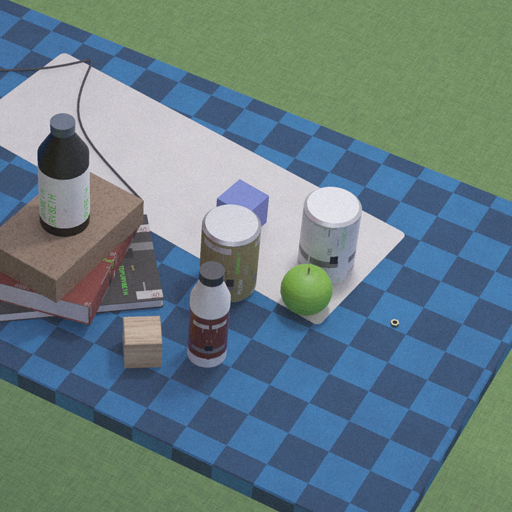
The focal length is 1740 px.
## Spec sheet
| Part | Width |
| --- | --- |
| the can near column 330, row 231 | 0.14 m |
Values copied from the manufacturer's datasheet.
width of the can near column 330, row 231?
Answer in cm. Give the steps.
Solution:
Physical size ≈ 14.0 cm (given)
There's nothing to calculate: the width is 14.0 cm.
